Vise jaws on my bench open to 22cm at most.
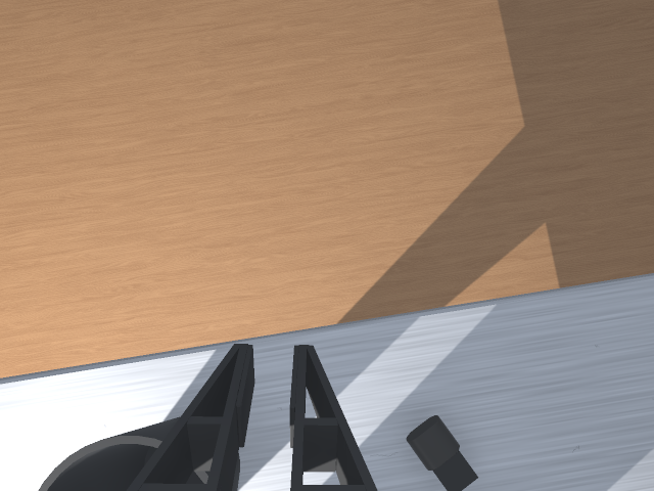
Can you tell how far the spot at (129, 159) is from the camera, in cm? 123.2 cm
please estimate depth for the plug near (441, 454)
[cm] 24.9 cm
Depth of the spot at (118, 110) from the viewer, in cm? 124.7 cm
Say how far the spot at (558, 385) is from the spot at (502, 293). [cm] 97.1 cm
